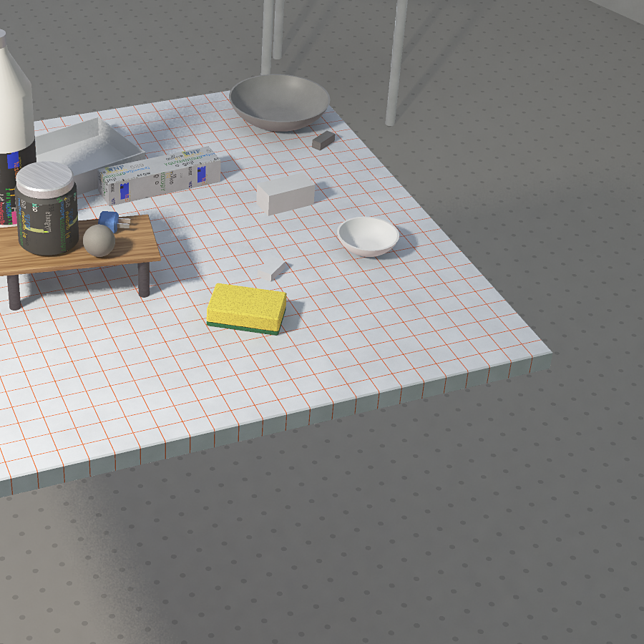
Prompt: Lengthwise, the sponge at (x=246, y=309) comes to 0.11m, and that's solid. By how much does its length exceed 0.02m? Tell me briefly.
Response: Going by the figure you gave, it's 0.09m.

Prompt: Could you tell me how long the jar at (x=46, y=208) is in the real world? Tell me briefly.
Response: The overall length of the jar at (x=46, y=208) works out to 0.14m.

